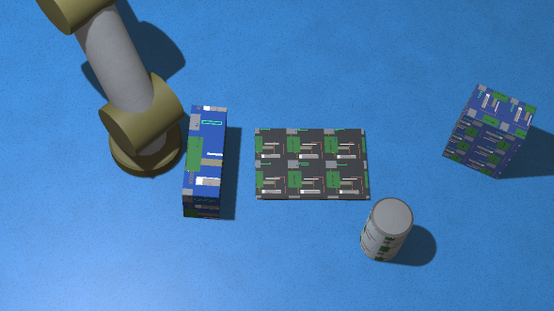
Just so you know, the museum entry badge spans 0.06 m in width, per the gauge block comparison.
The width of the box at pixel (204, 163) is 0.06 m.
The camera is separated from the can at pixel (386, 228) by 1.34 m.
